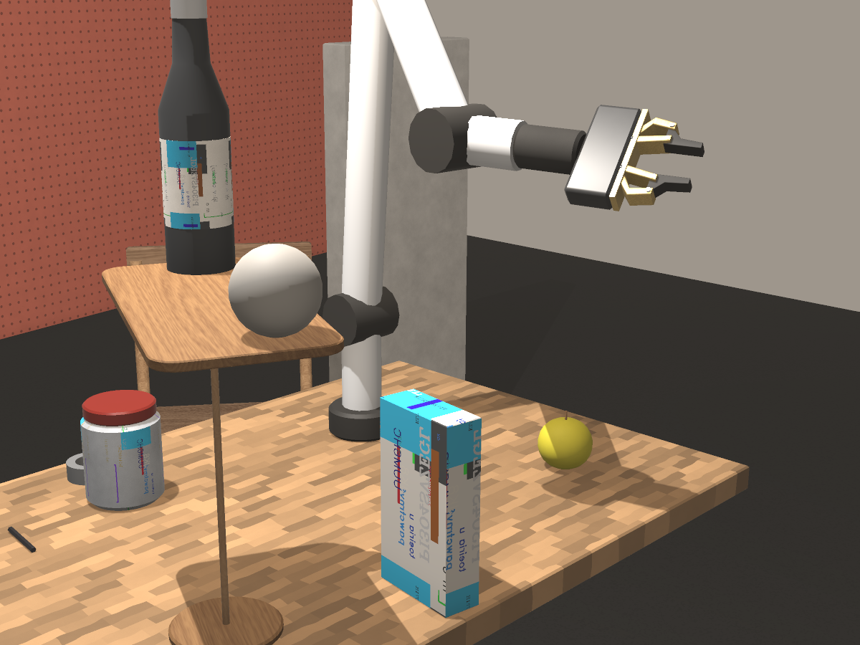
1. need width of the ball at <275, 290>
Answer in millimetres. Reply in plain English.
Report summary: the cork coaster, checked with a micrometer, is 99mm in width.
The ball at <275, 290> has a width of 65mm.
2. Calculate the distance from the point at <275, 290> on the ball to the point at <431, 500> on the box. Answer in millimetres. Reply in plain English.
From the point at <275, 290> on the ball to the point at <431, 500> on the box it is 304mm.
